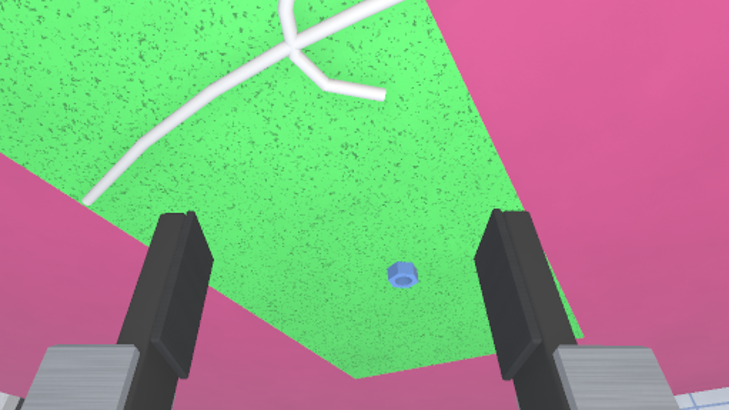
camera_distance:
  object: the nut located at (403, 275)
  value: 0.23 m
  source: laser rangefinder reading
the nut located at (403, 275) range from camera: 0.23 m
